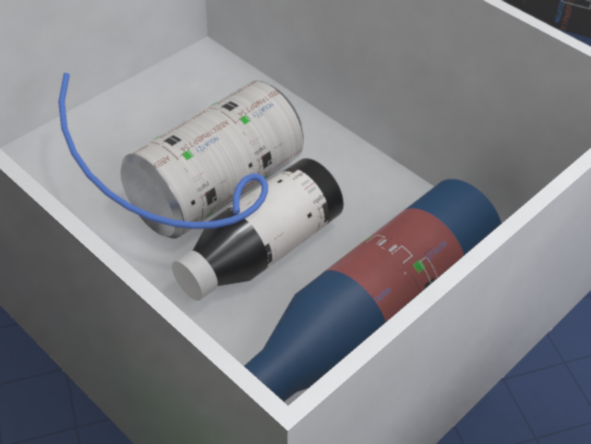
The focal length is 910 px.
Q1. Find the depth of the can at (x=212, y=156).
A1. Looks like 613 millimetres.

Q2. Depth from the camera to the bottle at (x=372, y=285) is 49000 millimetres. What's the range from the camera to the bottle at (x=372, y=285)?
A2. About 542 millimetres, going by the photo. Is 49000 millimetres a typo?

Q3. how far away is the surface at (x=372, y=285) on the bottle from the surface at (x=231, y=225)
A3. Somewhere around 104 millimetres.

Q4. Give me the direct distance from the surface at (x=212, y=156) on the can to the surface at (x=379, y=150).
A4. Roughly 154 millimetres.

